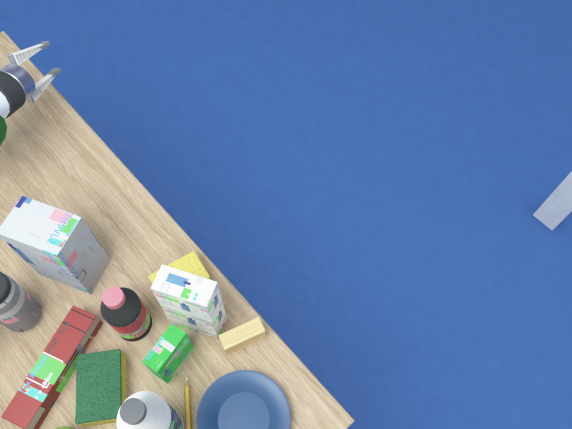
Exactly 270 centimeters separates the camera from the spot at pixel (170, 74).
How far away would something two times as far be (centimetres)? 540
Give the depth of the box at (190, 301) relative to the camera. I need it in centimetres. 91.5
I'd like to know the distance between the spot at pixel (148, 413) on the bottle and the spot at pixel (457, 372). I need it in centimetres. 150.8
